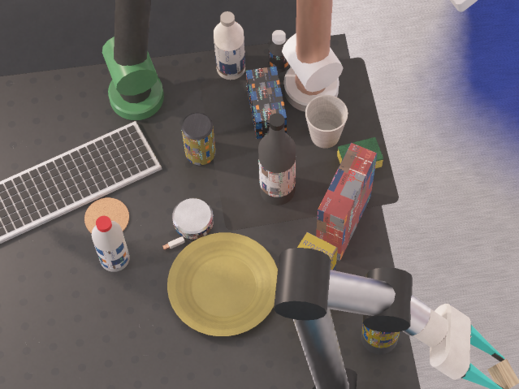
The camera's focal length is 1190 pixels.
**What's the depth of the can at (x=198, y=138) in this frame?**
roughly 2.48 m

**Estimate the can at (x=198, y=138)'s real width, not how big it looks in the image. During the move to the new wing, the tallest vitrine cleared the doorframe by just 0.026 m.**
roughly 0.06 m

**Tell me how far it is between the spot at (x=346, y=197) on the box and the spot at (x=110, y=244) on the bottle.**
roughly 0.48 m

